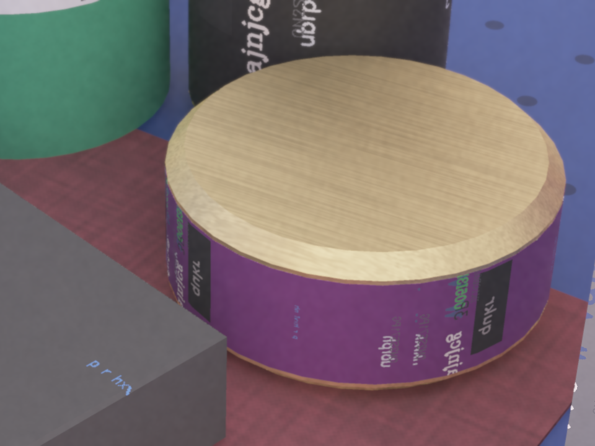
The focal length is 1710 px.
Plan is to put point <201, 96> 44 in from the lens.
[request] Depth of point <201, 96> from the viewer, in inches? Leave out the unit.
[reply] 16.8
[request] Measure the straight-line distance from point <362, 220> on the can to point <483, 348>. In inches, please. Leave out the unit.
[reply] 1.5
